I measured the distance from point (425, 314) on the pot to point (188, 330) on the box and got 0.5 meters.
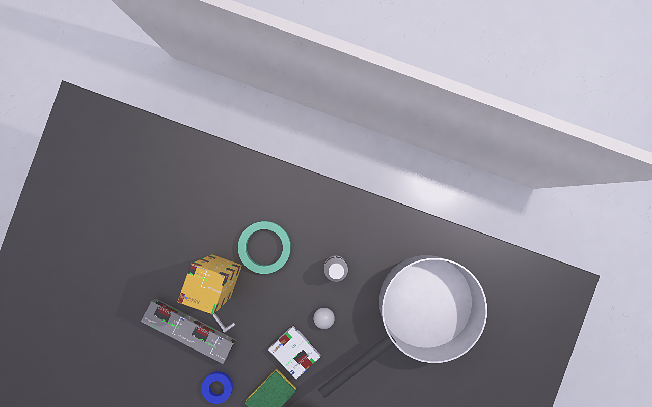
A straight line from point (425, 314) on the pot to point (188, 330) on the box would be 0.5 meters long.
